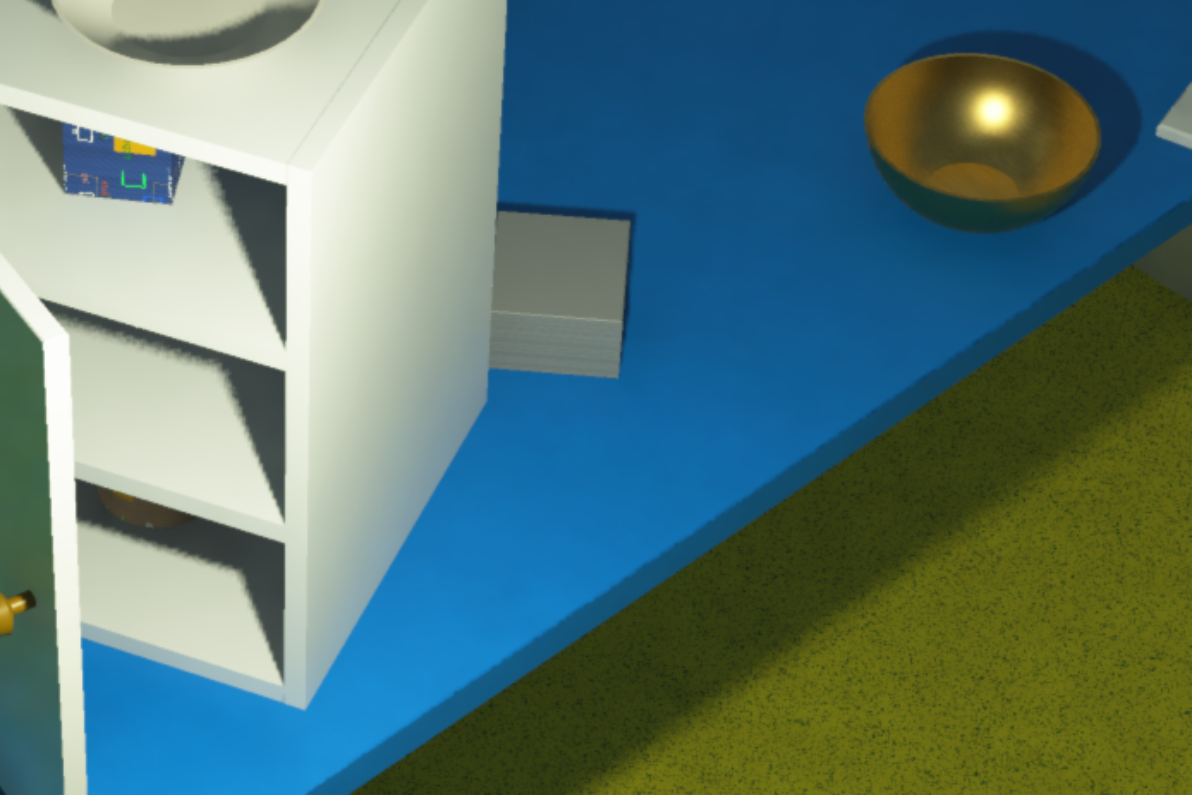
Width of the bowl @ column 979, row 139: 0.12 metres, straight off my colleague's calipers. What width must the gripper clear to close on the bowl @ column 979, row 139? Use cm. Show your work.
Actual size = 12.0 cm, as given
So the width is 12.0 cm.
